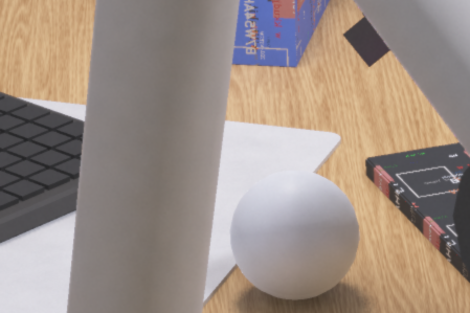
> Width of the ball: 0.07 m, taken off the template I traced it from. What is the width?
0.07 m
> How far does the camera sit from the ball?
1.8 m
